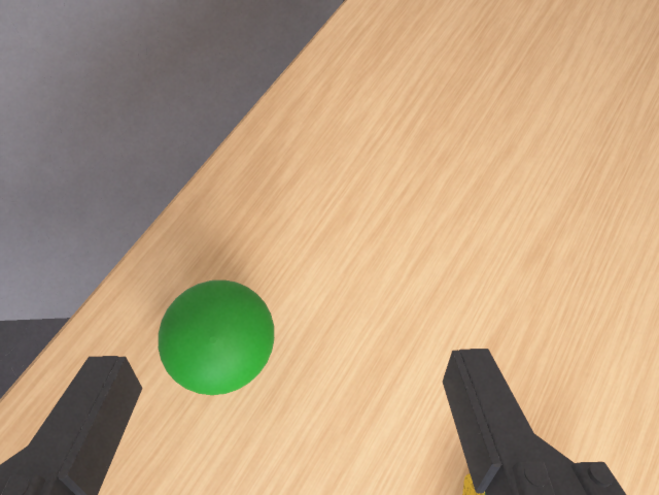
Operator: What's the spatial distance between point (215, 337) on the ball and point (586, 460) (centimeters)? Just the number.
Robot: 26.3
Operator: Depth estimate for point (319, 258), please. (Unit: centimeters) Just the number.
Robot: 23.5
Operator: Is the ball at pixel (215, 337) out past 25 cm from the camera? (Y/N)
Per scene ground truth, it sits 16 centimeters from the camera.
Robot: N.
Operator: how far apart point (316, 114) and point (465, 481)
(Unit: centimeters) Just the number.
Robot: 25.2
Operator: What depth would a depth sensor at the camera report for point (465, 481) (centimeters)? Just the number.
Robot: 22.5
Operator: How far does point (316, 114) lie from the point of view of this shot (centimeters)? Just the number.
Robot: 25
